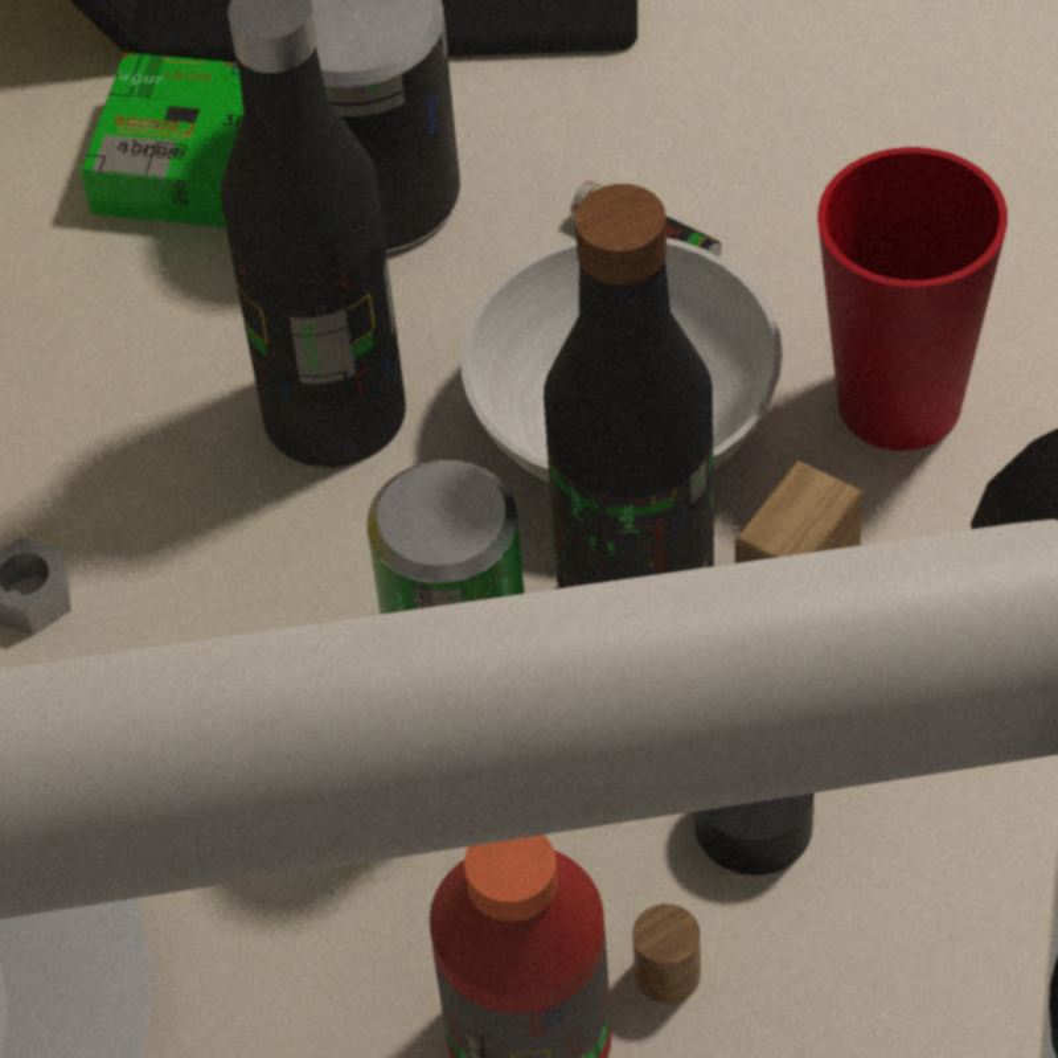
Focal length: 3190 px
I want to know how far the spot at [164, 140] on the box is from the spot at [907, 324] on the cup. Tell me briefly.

Estimated: 35.1 cm.

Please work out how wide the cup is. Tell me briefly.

Close to 6.3 cm.

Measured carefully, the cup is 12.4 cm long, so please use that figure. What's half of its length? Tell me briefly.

That would be 6.2 cm.

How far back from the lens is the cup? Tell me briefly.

It's 121.1 cm away.

